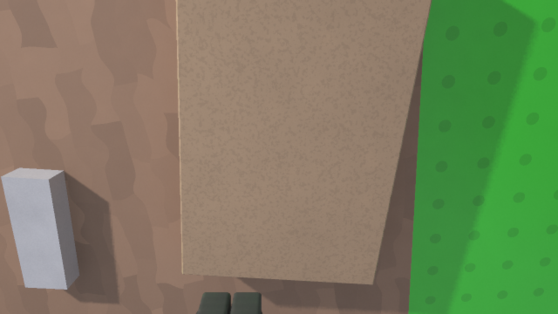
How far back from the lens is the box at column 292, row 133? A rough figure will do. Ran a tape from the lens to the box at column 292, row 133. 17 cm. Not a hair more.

17 cm

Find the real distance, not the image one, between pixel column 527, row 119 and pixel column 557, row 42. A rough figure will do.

roughly 5 cm

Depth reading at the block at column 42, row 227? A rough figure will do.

roughly 20 cm

